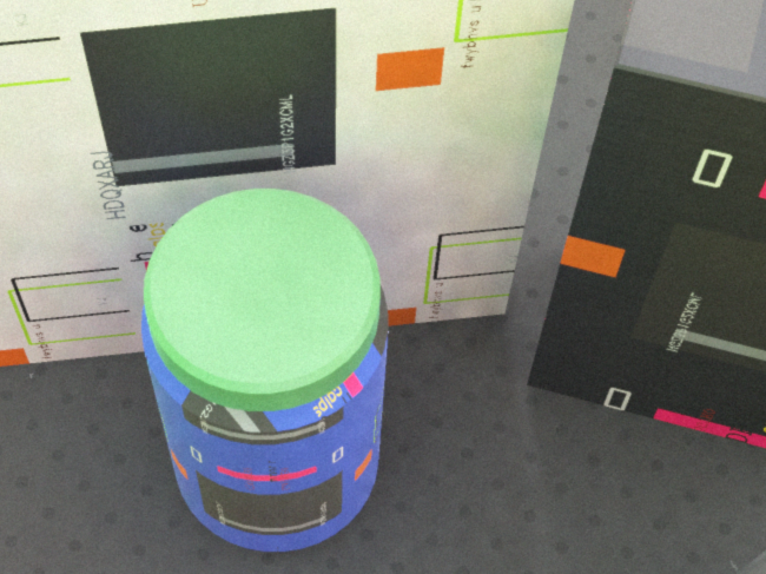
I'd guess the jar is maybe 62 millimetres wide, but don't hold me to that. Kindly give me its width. 65 millimetres.
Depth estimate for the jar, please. 377 millimetres.
